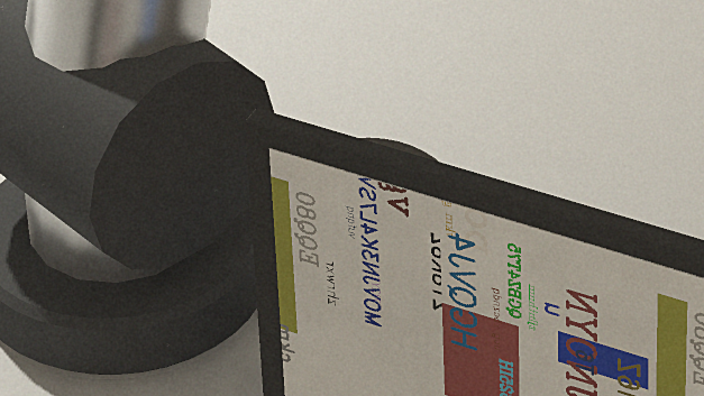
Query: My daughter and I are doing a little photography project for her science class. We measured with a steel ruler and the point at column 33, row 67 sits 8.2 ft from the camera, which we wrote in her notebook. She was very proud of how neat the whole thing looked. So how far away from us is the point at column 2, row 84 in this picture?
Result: 8.2 ft
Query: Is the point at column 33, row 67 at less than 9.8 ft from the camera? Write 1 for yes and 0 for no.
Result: 1
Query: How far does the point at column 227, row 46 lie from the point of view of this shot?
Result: 9.3 ft
